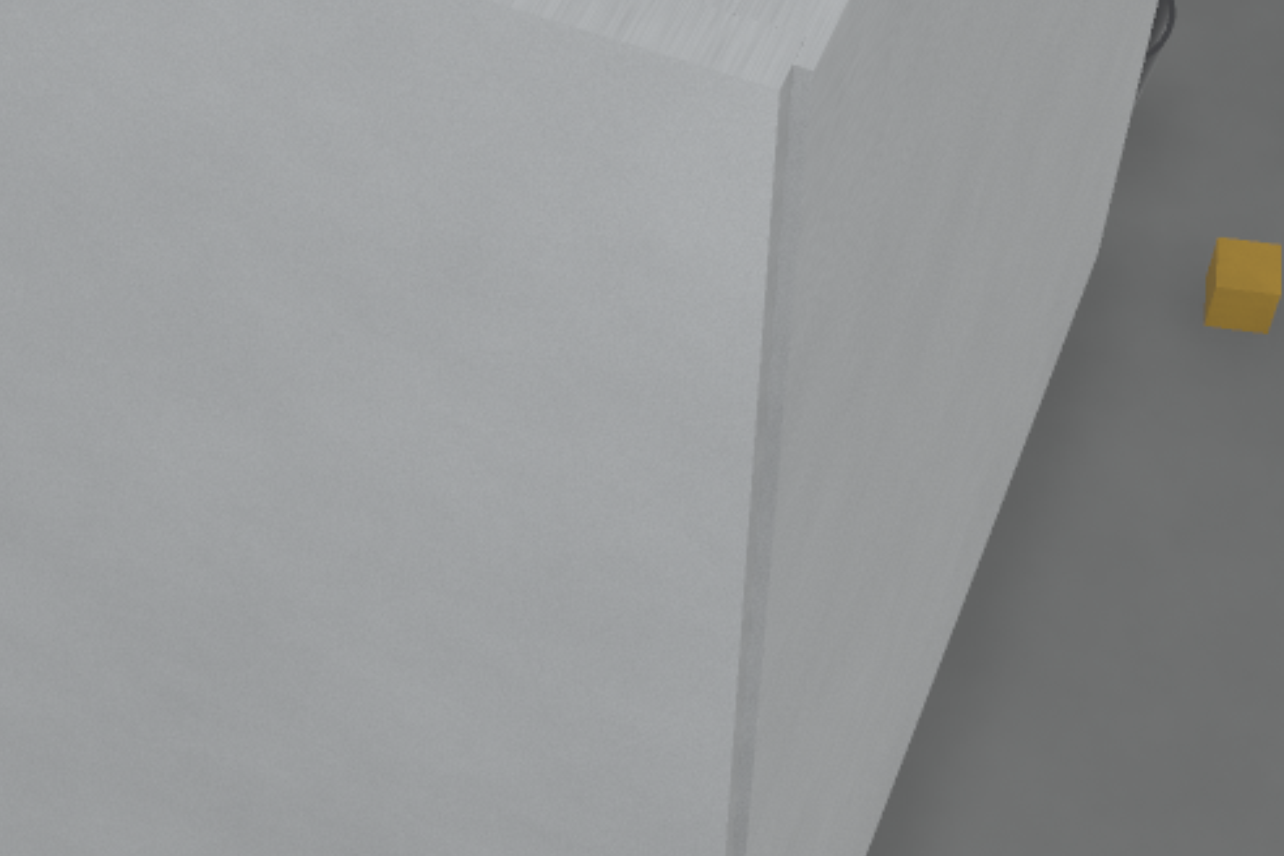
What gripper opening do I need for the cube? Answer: 33 millimetres
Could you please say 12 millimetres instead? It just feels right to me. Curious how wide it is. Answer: 33 millimetres
